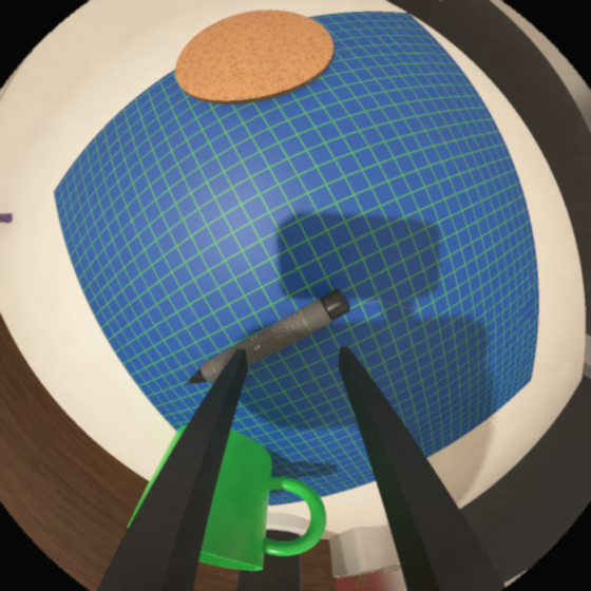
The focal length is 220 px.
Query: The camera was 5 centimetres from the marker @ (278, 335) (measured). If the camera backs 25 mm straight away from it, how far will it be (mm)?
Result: 75 mm.
